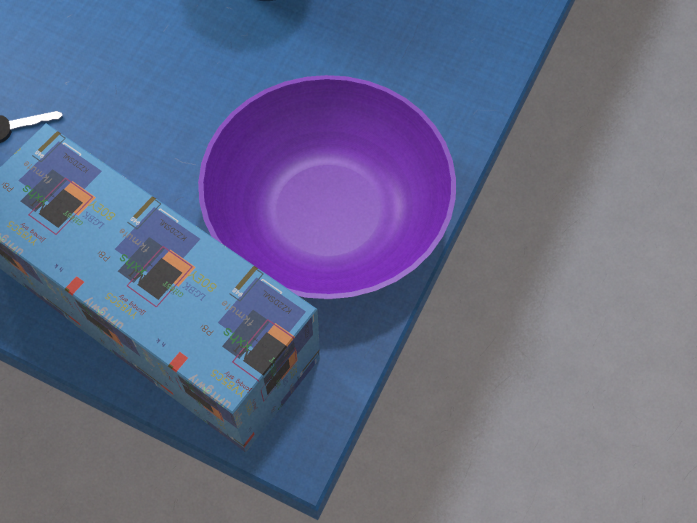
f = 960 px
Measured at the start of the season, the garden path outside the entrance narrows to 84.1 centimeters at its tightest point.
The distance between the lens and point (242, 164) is 59.9 centimeters.
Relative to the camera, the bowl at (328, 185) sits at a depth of 60.9 centimeters.
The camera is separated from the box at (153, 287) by 49.8 centimeters.
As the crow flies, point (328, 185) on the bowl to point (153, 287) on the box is 15.4 centimeters.
